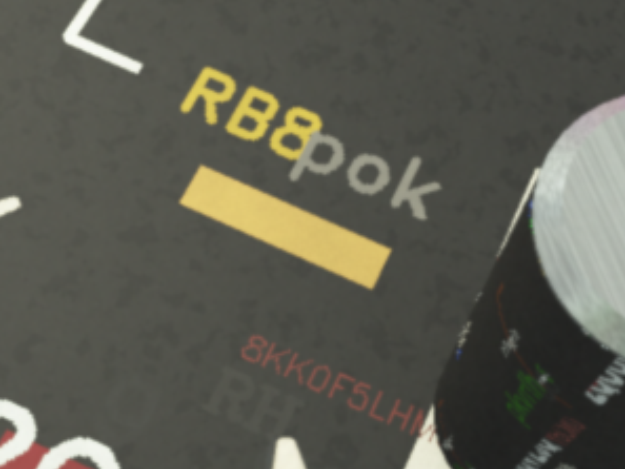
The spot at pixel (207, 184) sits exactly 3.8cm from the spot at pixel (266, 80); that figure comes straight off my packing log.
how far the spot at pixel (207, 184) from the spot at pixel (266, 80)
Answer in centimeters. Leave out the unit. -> 3.8
